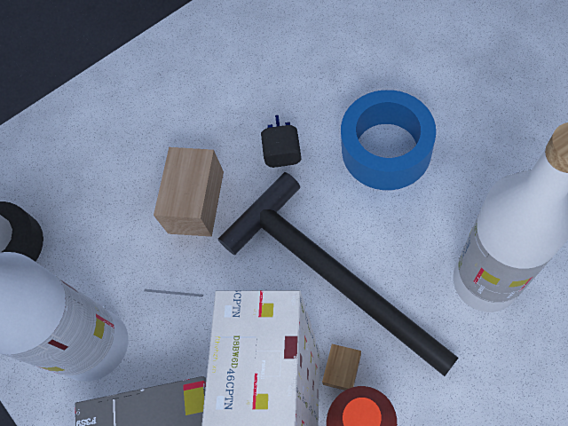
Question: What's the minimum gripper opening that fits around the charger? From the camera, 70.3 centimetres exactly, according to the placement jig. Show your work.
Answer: Depth ≈ 70.3 cm (given)
Endpoints: (262, 143), (297, 138)
Span in the image = √((297 - 262)² + (143 - 138)²) = 35 px
Focal length ≈ 590 px
Actual span = depth × span in the image / focal length = 70.3 × 35 / 590 = 4.2 cm
